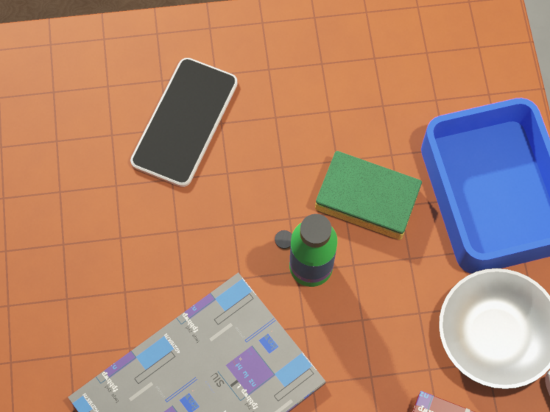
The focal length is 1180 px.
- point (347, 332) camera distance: 120.3 cm
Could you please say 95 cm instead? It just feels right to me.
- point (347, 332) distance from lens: 120.3 cm
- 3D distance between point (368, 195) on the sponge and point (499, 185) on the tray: 14.6 cm
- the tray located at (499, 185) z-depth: 126 cm
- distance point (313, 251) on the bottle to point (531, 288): 23.7 cm
